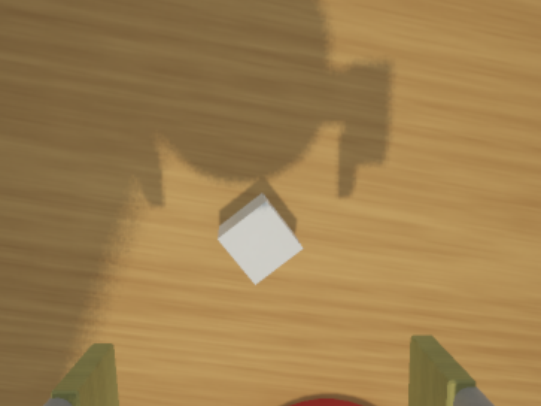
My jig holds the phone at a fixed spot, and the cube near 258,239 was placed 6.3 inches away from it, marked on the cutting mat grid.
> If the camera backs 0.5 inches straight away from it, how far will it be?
6.8 inches.
